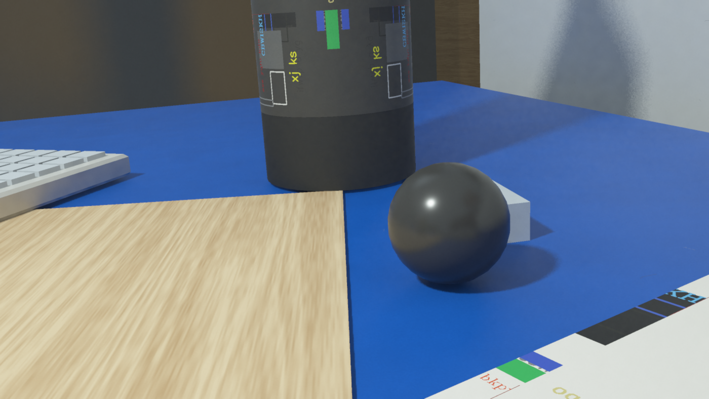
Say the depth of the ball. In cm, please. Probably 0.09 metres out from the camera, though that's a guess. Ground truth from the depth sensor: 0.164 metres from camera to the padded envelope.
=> approximately 23.3 cm
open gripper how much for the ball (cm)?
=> approximately 4.1 cm
